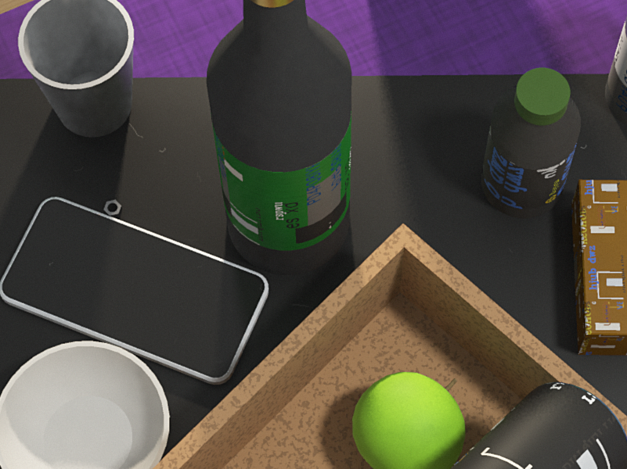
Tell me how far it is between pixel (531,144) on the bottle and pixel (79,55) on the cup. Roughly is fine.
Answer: 0.3 meters
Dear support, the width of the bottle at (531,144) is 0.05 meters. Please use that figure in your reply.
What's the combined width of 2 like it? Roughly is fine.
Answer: 0.1 meters
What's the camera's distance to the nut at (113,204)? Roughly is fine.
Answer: 1.07 meters
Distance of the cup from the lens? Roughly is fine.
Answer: 1.09 meters
